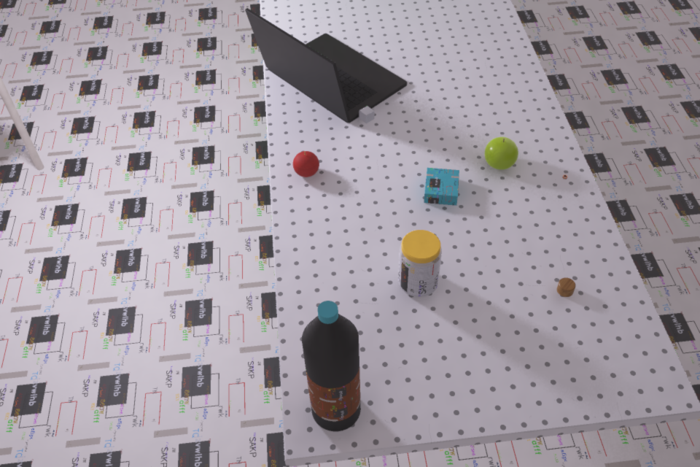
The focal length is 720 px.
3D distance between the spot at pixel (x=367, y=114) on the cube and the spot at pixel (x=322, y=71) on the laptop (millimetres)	160
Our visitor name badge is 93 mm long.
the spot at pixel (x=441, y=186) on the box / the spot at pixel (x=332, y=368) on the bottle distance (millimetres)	631
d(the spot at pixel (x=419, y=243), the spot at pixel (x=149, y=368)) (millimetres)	1175
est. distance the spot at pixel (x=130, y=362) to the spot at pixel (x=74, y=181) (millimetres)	870
